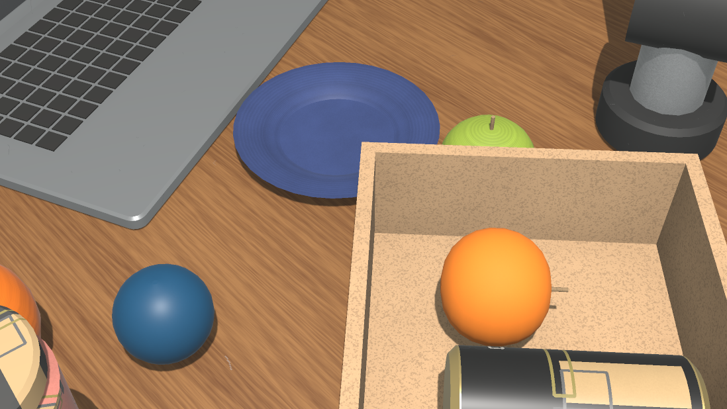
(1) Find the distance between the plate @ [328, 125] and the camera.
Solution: around 63.8 centimeters
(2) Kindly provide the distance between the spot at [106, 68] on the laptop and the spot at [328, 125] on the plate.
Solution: around 18.6 centimeters
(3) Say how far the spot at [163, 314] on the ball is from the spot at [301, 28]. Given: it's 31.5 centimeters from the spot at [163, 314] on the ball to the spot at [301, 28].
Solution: 31.5 centimeters
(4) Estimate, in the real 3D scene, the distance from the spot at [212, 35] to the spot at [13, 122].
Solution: around 16.1 centimeters
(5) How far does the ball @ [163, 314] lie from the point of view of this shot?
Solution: around 43.2 centimeters
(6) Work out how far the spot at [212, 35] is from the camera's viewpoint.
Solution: around 65.9 centimeters
